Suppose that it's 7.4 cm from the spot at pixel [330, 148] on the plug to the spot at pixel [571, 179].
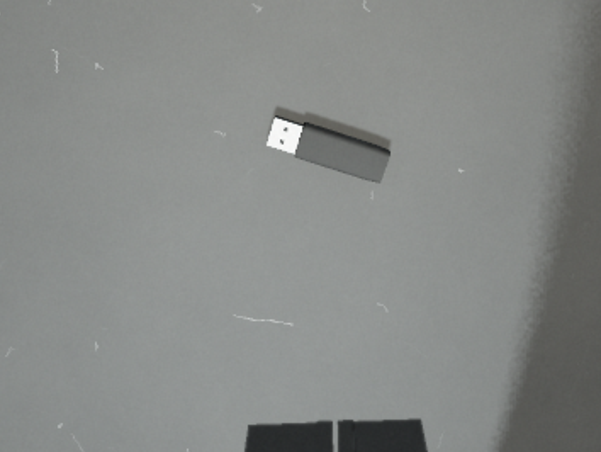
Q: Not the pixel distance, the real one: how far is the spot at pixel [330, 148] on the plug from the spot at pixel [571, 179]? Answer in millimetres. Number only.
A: 74
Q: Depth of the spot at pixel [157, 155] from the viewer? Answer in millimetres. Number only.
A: 256
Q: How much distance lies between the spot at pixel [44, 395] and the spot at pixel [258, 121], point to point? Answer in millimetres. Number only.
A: 117
